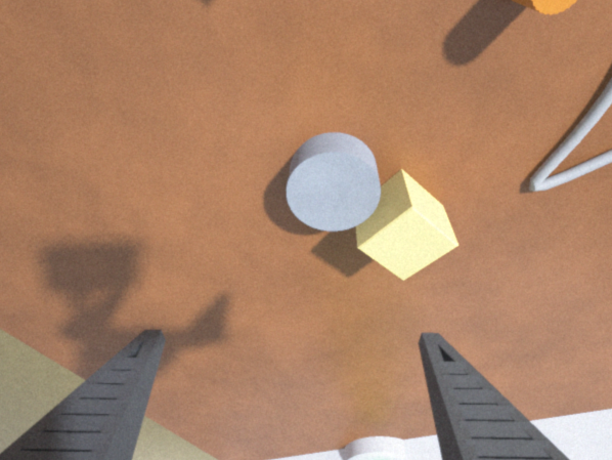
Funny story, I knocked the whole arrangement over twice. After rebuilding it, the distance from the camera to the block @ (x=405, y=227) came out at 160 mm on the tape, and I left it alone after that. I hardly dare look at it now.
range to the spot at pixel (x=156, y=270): 231 mm
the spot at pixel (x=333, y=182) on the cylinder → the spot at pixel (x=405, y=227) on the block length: 37 mm
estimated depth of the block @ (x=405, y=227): 160 mm
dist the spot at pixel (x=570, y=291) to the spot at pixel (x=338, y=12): 206 mm
